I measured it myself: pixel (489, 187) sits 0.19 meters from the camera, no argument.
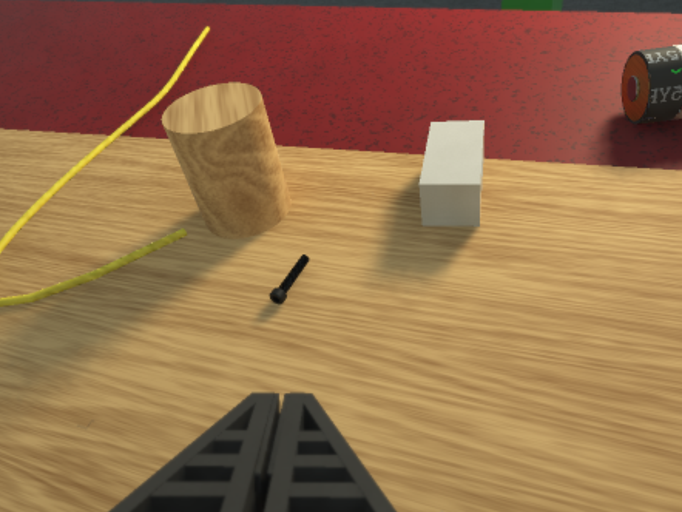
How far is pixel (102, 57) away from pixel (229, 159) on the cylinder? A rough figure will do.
0.24 meters
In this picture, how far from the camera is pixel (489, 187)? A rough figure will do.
0.19 meters
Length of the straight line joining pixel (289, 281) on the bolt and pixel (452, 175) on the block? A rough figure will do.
0.06 meters
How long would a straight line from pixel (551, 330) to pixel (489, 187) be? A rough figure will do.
0.07 meters
